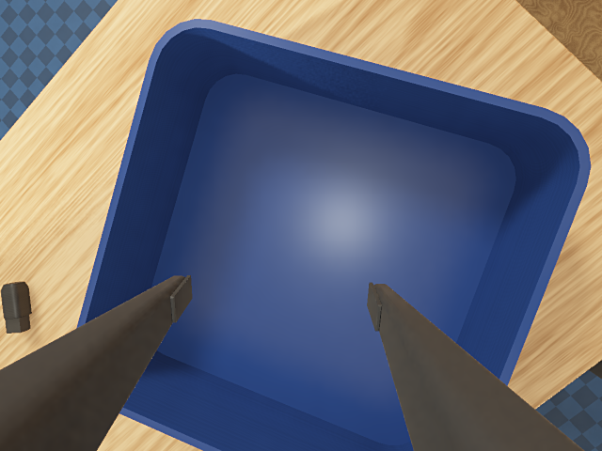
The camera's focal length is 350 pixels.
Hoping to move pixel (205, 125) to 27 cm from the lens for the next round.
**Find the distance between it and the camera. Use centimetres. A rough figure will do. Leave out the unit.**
33

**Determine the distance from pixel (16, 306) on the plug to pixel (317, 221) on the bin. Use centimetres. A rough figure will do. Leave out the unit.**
32

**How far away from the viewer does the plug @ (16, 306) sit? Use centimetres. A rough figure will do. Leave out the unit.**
35

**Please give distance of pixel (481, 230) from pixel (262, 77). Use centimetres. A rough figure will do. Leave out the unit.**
23

